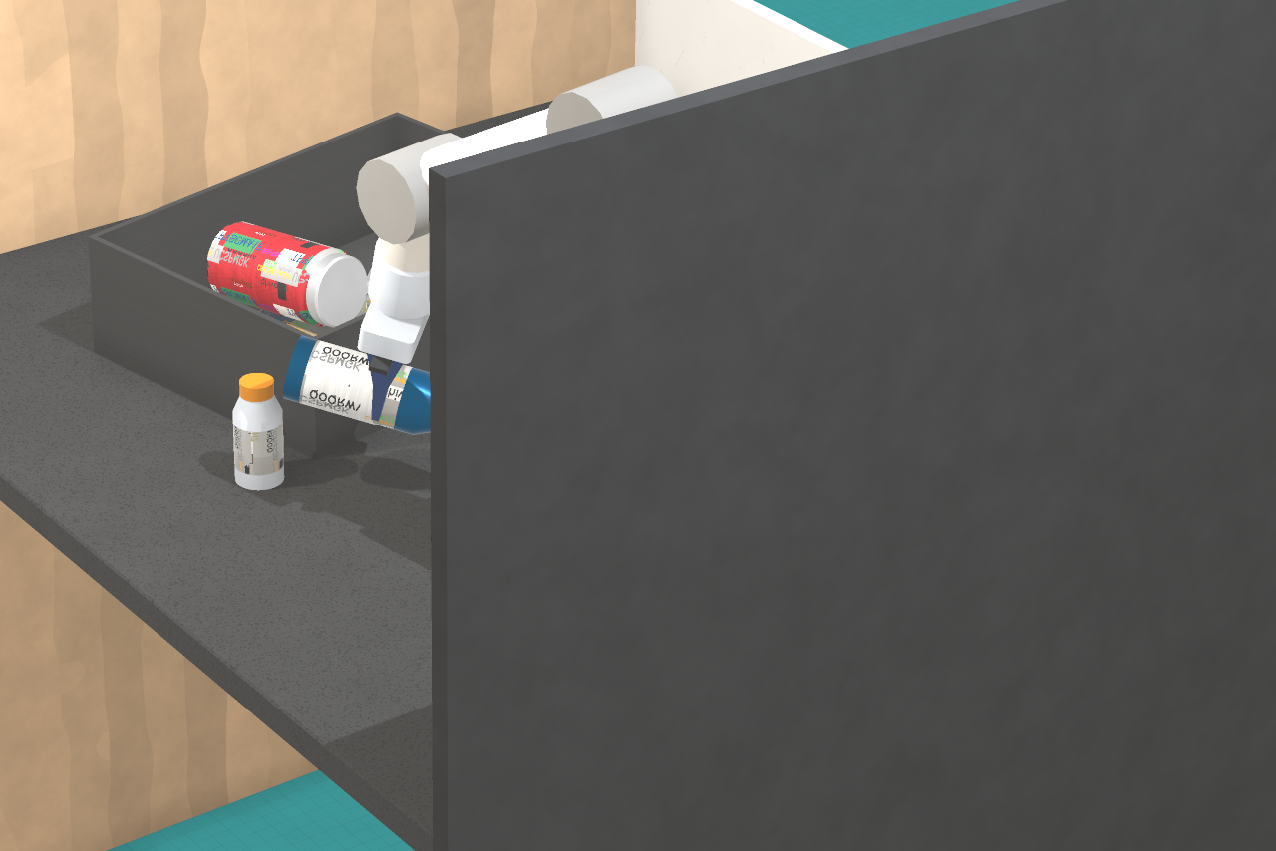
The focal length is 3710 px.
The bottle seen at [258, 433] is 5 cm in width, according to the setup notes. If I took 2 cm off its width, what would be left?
Going by the figure you gave, it's 3 cm.
